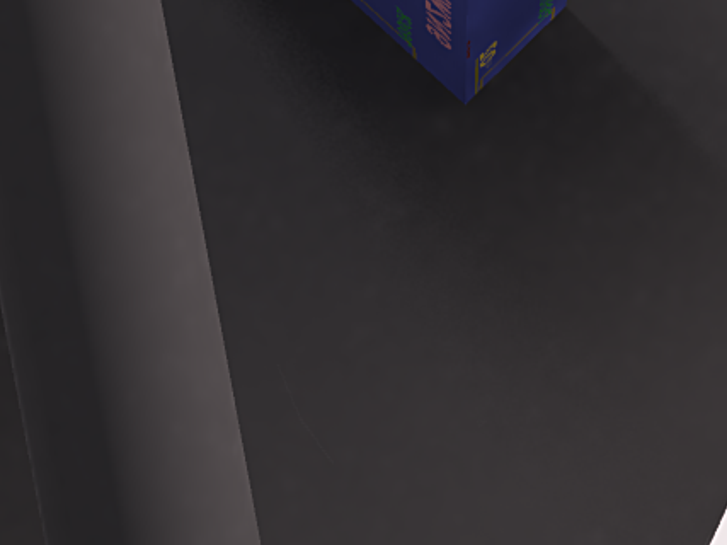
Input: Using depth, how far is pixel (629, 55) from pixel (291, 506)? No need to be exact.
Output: Around 0.22 meters, point to point.
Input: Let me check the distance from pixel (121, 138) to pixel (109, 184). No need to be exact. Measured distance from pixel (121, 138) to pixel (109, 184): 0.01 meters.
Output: 0.01 meters
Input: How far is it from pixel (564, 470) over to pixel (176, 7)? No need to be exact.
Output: 0.25 meters
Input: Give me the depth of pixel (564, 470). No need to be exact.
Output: 0.95 meters from the camera.
